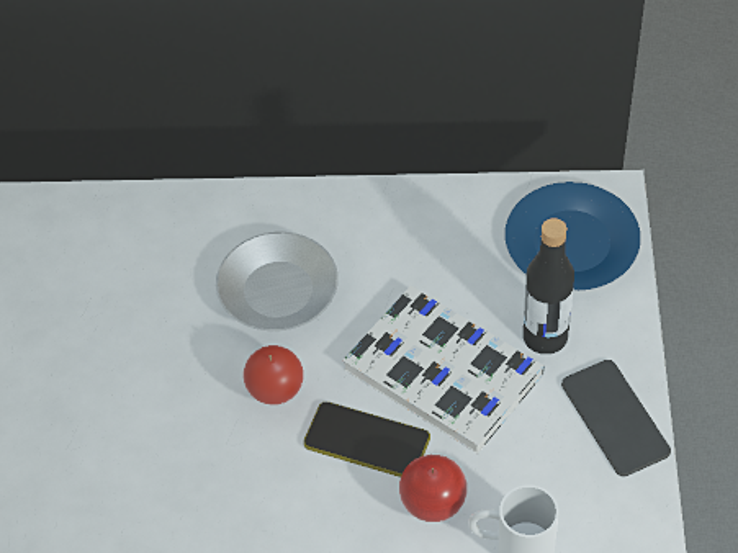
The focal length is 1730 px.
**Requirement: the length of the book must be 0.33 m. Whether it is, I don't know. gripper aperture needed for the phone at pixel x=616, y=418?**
0.08 m

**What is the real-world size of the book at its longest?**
0.22 m end to end.

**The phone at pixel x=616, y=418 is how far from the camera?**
Depth: 2.19 m.

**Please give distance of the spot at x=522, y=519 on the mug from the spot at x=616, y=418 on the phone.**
~0.19 m

